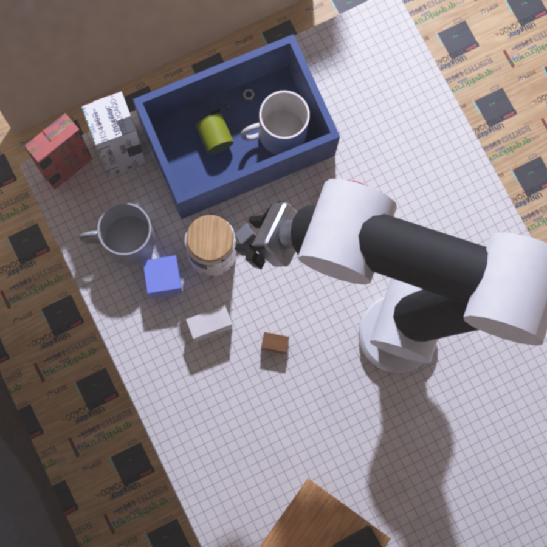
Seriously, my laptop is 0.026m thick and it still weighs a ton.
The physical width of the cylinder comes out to 0.05m.
